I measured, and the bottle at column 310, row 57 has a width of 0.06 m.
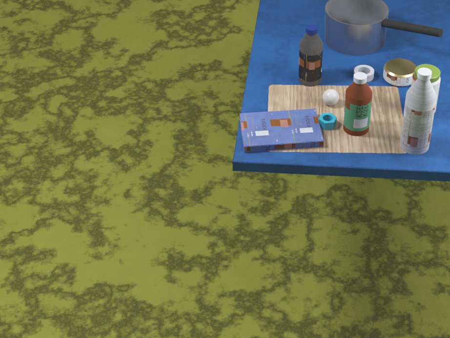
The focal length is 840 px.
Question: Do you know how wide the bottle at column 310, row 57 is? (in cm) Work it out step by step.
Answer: Actual size ≈ 6.0 cm, as given
So the width is 6.0 cm.
